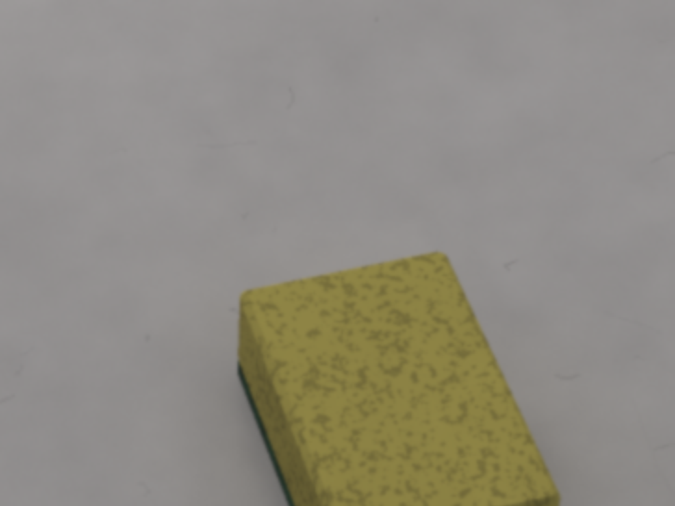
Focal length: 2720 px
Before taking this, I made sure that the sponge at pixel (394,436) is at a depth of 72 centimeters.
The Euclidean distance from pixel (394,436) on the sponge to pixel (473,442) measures 2.1 centimeters.
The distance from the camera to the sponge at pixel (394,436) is 72 centimeters.
